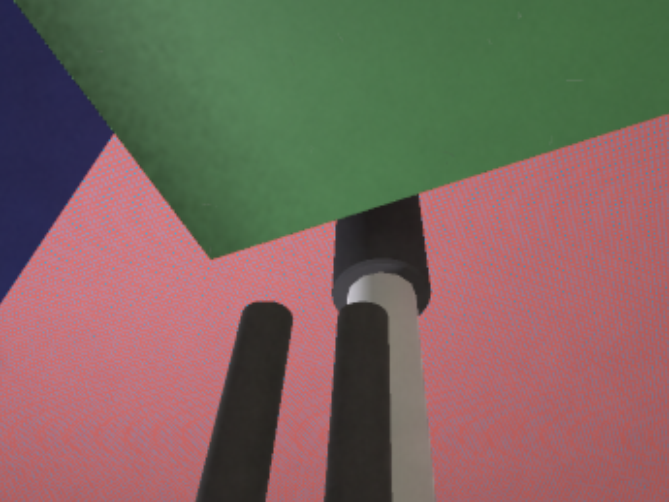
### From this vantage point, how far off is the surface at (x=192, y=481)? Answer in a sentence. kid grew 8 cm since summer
The surface at (x=192, y=481) has a depth from the camera of 220 cm.

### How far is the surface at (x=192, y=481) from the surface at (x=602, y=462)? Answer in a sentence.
The segment joining the surface at (x=192, y=481) and the surface at (x=602, y=462) has a length of 146 cm.

